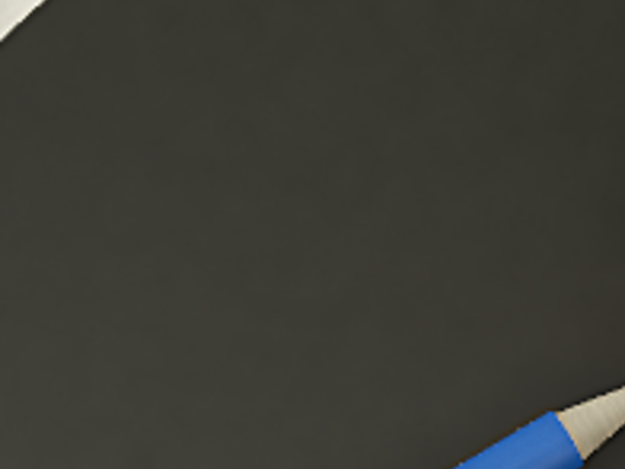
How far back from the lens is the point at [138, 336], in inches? 11 inches
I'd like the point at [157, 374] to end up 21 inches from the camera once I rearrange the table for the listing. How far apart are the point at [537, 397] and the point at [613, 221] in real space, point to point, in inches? 2.3 inches
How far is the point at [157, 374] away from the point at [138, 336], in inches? 0.6 inches
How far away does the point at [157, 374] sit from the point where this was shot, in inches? 10.6 inches
